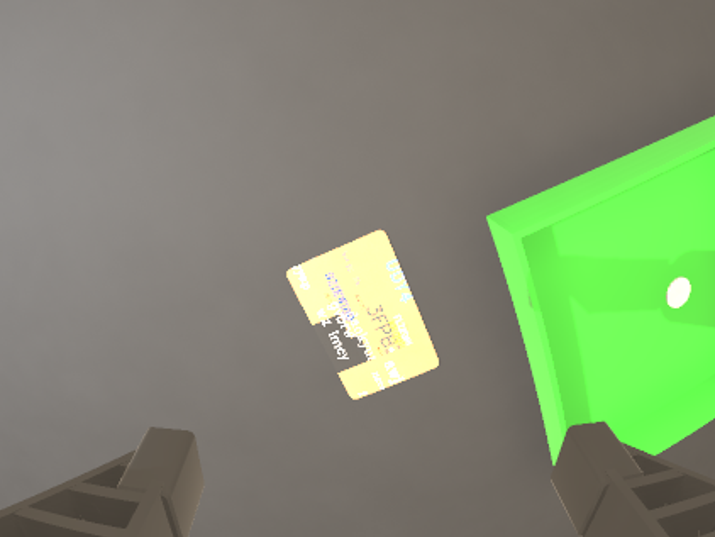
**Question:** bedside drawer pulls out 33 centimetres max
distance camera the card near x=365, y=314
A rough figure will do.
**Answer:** 24 centimetres

